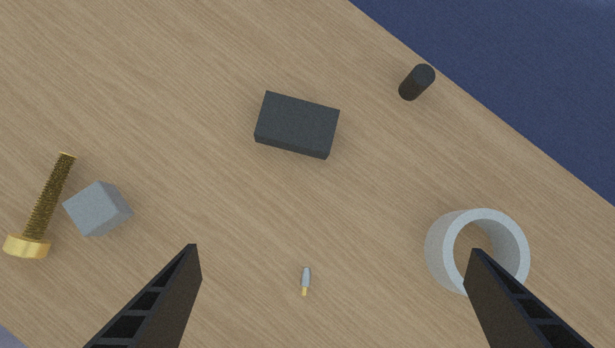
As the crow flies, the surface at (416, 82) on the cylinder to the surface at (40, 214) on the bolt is 0.432 m.
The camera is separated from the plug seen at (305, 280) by 0.393 m.
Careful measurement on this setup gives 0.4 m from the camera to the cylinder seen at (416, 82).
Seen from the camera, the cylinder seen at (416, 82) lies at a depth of 0.4 m.
